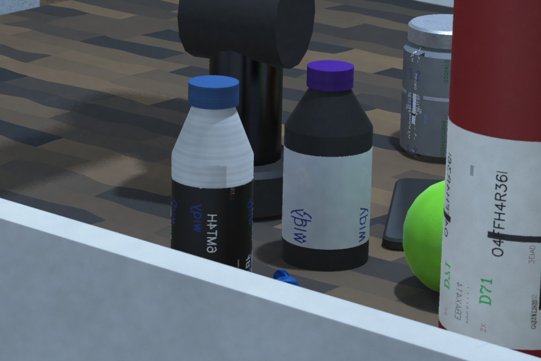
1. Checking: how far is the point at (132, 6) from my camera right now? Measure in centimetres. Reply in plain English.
Approximately 209 centimetres.
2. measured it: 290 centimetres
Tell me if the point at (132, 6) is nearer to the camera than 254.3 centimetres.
No.
